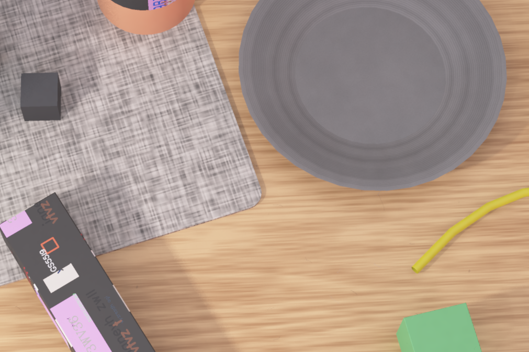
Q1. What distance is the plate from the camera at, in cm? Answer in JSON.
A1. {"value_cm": 107.9}

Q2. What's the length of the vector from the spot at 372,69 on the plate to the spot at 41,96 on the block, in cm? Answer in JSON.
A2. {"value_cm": 24.4}

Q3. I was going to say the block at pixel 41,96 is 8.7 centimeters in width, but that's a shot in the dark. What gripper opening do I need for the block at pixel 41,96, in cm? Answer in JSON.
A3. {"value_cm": 2.9}

